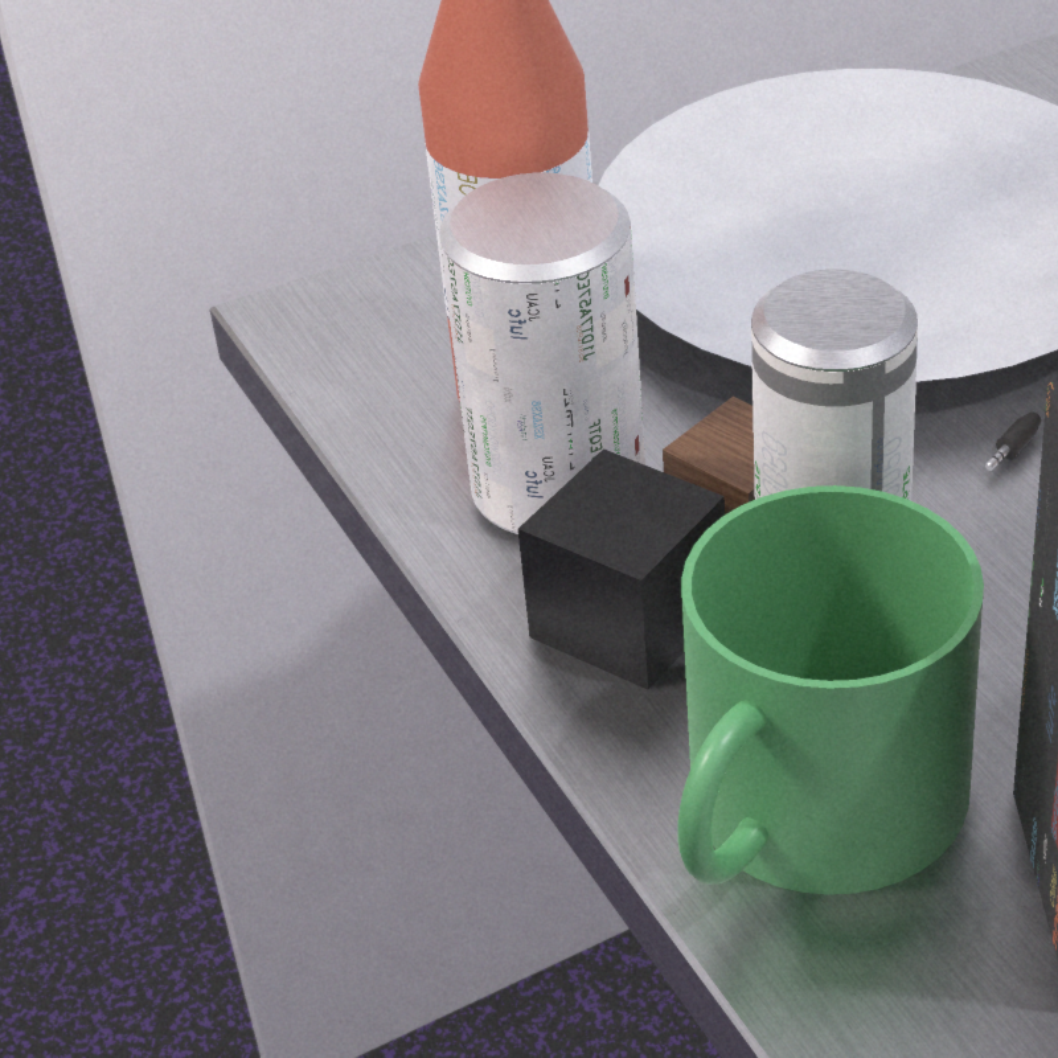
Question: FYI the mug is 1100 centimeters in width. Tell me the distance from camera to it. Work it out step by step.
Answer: 1100 centimeters can't be right, so I'll go by the picture.
Actual span ≈ 8.8 cm
Edges: (686, 687), (976, 692)
Span in the image = sqrt((976 - 686)^2 + (692 - 687)^2) = 290 px
Focal length ≈ 2300 px
Distance from the camera = focal length * actual span / span in the image = 2300 * 8.8 / 290 = 69.8 cm
